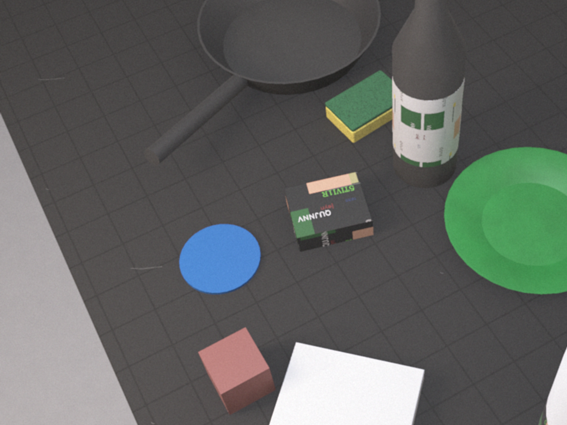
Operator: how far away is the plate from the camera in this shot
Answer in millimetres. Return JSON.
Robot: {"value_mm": 958}
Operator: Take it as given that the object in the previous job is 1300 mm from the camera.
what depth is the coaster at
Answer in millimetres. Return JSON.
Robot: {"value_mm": 948}
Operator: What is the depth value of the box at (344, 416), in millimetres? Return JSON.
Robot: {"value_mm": 820}
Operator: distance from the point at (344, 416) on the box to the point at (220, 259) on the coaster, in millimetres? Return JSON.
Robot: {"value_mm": 242}
